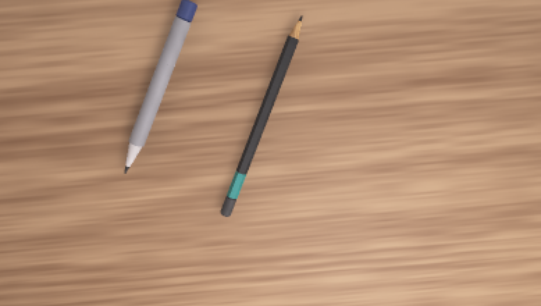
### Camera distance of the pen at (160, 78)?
~29 centimetres

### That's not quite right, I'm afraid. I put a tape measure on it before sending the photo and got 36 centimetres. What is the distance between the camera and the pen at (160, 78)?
36 centimetres

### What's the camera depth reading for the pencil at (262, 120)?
~37.3 centimetres

